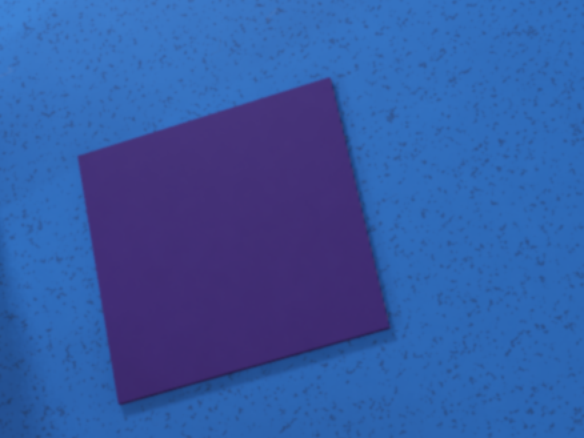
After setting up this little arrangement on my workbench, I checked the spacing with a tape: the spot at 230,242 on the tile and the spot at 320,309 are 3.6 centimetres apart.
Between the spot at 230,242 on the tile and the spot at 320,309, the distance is 3.6 centimetres.
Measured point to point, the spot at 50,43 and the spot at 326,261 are 12.5 centimetres apart.
